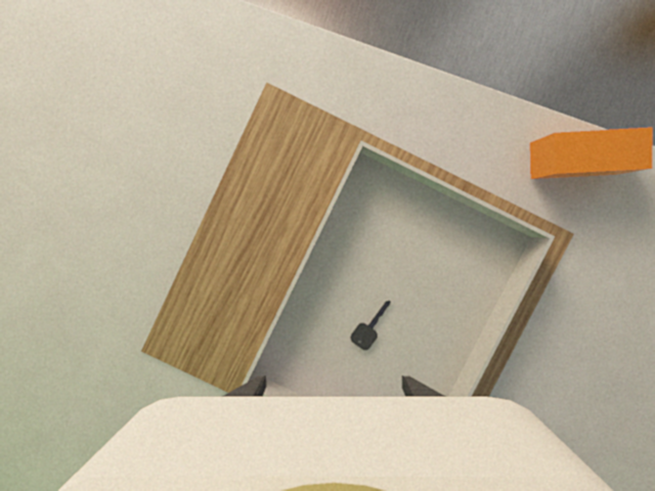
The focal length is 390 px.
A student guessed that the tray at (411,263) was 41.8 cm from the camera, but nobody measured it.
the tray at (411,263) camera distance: 38 cm
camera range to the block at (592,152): 33.7 cm
